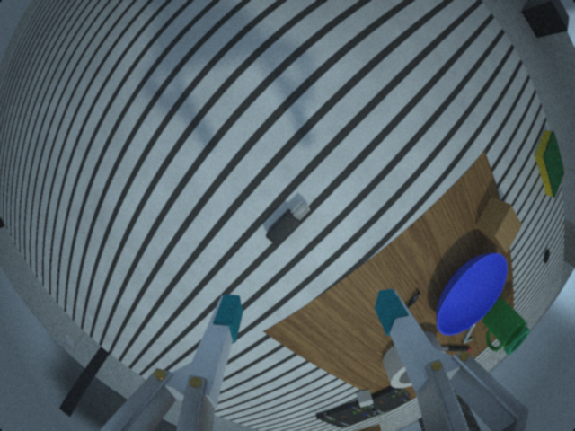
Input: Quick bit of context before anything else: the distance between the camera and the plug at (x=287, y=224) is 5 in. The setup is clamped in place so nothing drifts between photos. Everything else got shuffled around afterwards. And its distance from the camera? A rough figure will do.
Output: 5 in
